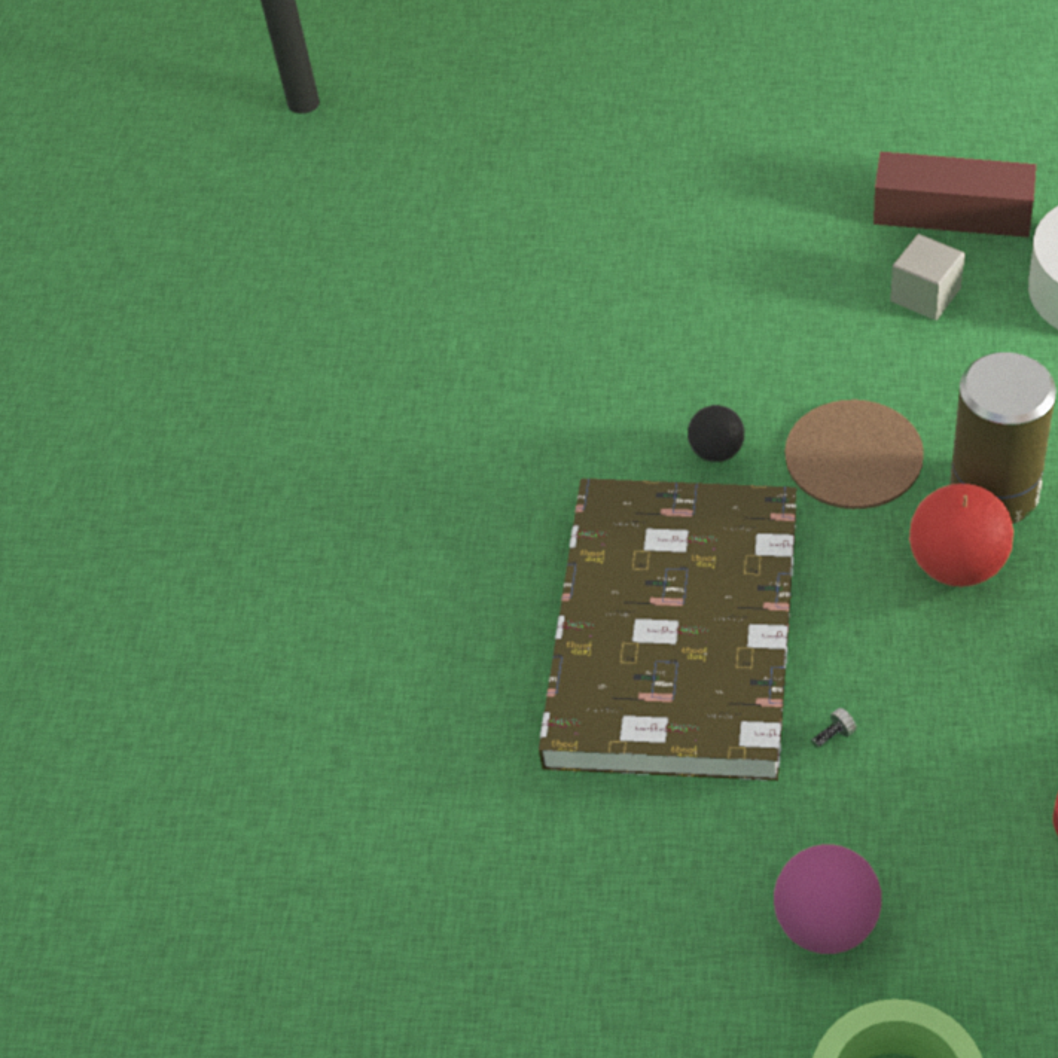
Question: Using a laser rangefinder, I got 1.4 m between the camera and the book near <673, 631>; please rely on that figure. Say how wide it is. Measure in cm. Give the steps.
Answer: Distance from the camera ≈ 140.0 cm (your figure)
Endpoints: (558, 621), (788, 636)
Size in pixels = √((788 − 558)² + (636 − 621)²) = 230 px
Focal length ≈ 1980 px
Actual size = distance from the camera × size in pixels / focal length = 140.0 × 230 / 1980 = 16.3 cm
